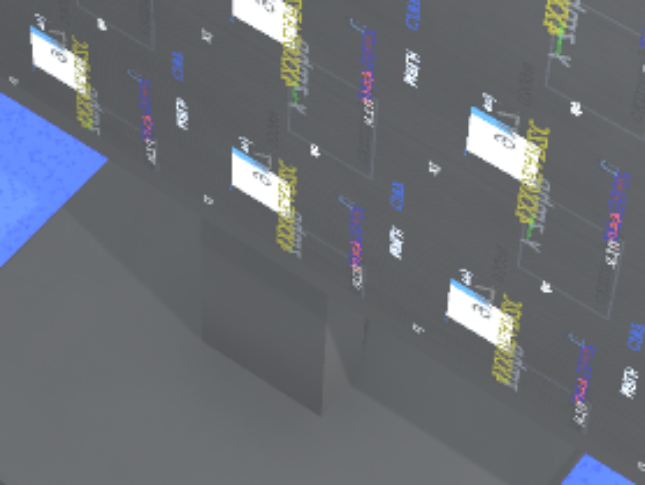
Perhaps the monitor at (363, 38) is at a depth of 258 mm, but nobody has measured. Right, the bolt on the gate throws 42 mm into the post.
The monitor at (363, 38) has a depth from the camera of 754 mm.
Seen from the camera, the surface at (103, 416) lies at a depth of 948 mm.
